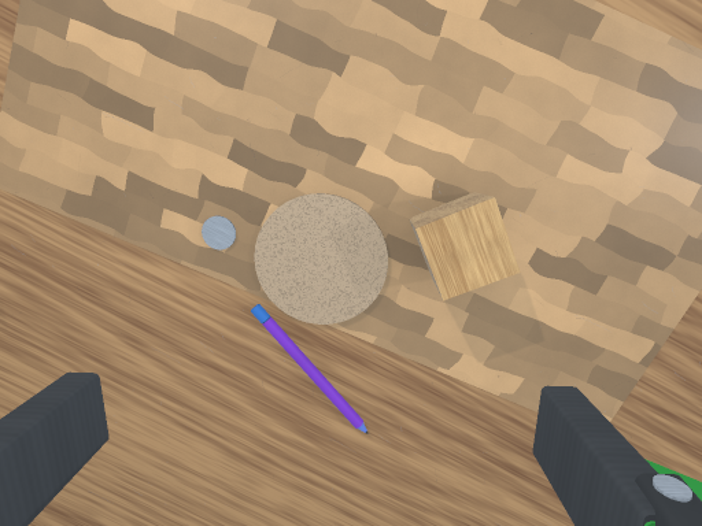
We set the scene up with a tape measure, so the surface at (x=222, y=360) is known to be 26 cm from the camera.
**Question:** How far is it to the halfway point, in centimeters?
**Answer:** That comes to 13 centimeters.

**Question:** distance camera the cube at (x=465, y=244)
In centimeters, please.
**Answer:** The depth is 19.2 centimeters.

